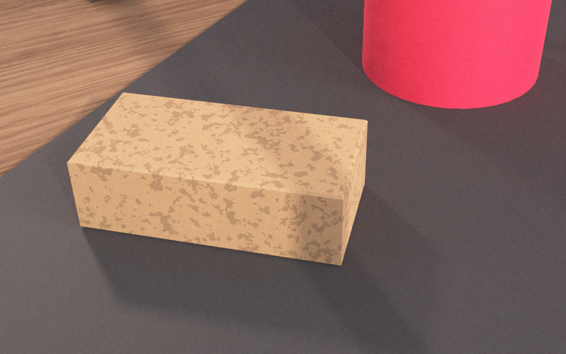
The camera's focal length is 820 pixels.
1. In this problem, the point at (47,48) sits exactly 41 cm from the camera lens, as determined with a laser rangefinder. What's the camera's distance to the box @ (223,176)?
That's 26.1 cm.
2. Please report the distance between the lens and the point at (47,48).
The camera is 41 cm from the point at (47,48).
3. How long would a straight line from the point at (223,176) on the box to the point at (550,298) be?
Straight line: 10.8 cm.
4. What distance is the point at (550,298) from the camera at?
Depth: 25.4 cm.
